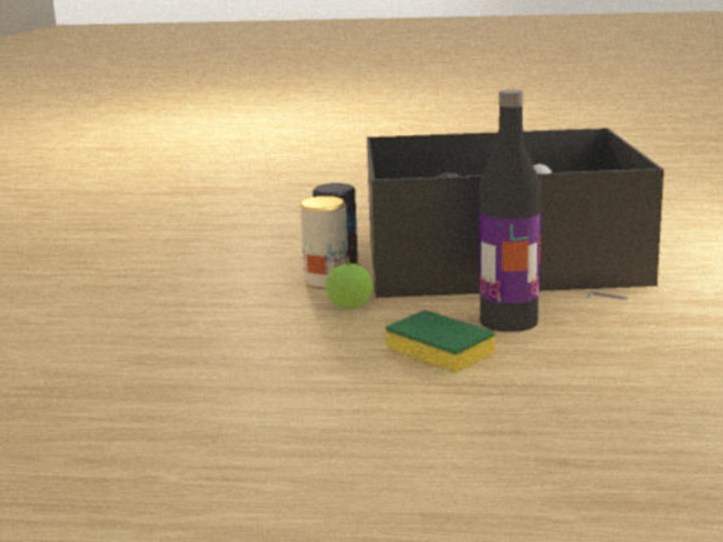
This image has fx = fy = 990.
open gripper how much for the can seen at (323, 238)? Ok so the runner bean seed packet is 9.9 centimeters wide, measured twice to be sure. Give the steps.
Distance ≈ 141.6 cm
Edges: (301, 243), (346, 241)
Size in pixels = √((346 − 301)² + (243 − 241)²) = 45 px
Actual size = distance × size in pixels / focal length = 141.6 × 45 / 990 = 6.4 cm
